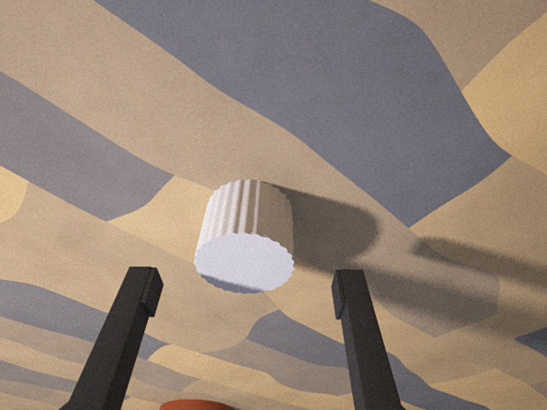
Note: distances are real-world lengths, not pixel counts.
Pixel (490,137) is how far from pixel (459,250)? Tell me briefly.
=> 7 cm
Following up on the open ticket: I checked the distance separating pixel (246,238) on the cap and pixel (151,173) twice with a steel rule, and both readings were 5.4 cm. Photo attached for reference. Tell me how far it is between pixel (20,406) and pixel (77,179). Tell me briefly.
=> Straight line: 39.9 cm.
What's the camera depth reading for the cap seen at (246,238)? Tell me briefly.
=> Depth: 11.7 cm.
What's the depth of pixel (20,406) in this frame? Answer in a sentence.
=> The depth is 37 cm.
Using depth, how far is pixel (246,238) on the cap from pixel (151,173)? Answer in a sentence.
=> It comes to 5.4 cm.
